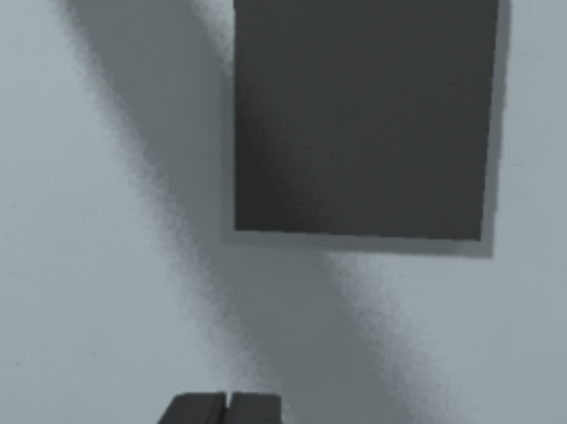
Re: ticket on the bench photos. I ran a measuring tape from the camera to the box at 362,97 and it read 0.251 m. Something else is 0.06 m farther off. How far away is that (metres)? 0.311 m
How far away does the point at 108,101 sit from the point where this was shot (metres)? 0.287 m
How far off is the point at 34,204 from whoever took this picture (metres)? 0.3 m
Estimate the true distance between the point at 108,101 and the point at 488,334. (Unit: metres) 0.181 m
